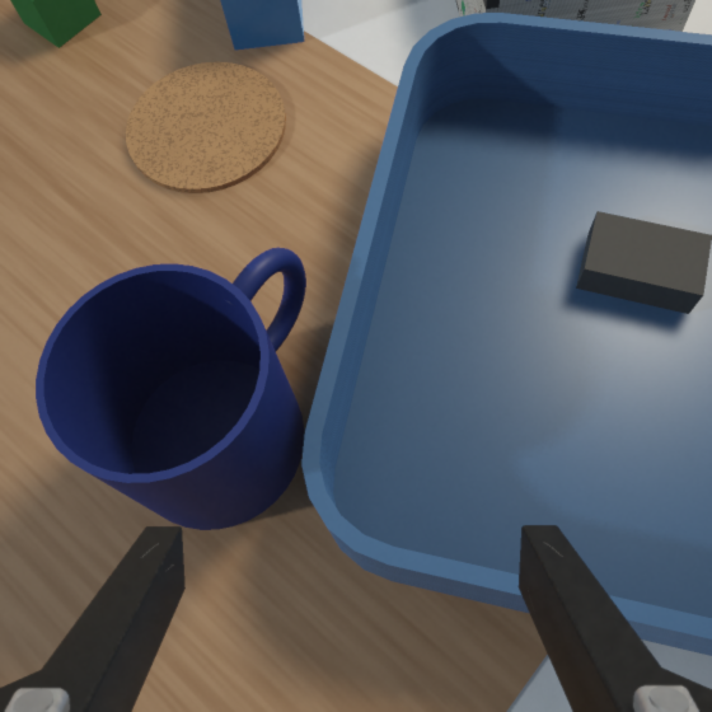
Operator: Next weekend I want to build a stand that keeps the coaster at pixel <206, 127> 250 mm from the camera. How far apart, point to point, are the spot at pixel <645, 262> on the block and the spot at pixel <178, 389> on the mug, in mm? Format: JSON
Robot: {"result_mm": 228}
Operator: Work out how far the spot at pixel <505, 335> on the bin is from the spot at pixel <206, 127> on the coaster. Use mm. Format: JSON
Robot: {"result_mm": 207}
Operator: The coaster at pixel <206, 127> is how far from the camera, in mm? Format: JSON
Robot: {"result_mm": 403}
